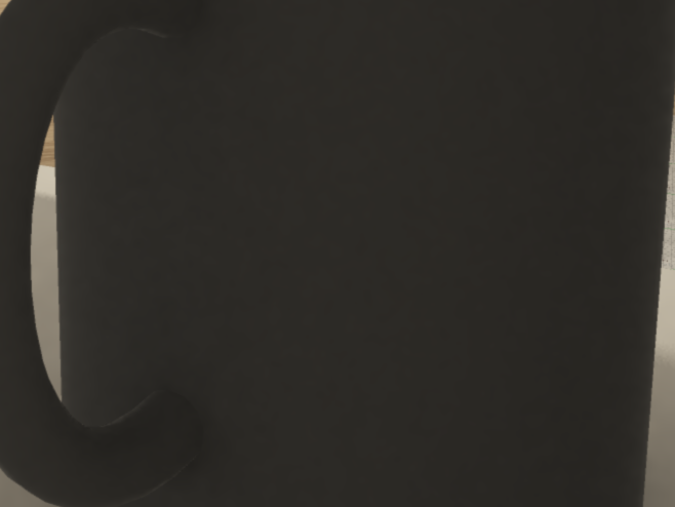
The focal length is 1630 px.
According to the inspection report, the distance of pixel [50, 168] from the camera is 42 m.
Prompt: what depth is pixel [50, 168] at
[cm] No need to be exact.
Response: 42 m can't be right. It looks like about 42cm.

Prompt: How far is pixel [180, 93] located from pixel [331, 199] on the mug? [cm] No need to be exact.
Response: ~2cm

